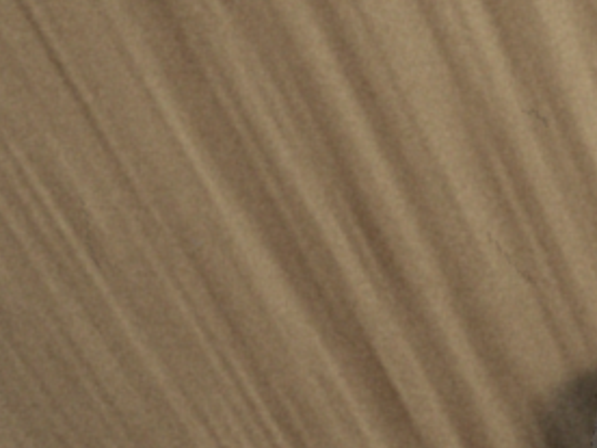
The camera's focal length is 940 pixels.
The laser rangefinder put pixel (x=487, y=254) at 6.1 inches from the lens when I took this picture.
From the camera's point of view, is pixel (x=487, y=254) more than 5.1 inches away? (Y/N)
Y.
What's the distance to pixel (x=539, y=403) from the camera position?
The camera is 6.4 inches from pixel (x=539, y=403).
